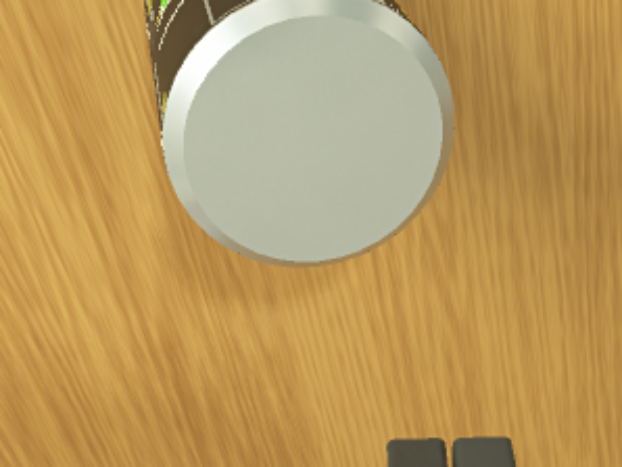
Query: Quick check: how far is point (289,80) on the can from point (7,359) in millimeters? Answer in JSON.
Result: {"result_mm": 213}
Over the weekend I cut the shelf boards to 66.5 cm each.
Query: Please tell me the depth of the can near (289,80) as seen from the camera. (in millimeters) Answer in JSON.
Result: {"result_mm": 215}
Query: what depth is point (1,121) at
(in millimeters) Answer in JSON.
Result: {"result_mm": 336}
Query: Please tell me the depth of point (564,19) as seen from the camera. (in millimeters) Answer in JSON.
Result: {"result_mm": 351}
